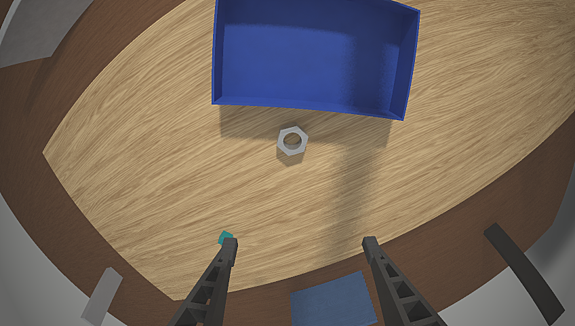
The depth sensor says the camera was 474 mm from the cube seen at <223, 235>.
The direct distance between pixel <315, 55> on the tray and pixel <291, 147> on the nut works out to 161 mm.
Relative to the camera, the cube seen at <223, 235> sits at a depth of 474 mm.
